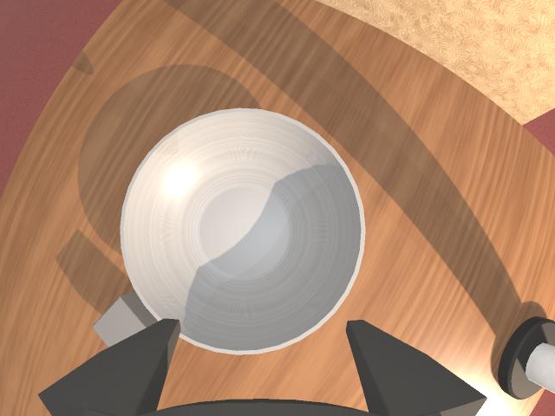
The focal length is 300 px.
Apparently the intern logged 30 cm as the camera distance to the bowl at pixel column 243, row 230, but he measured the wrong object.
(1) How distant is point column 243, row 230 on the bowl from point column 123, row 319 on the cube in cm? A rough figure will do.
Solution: 11 cm.
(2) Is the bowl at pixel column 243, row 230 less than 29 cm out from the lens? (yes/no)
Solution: Yes.
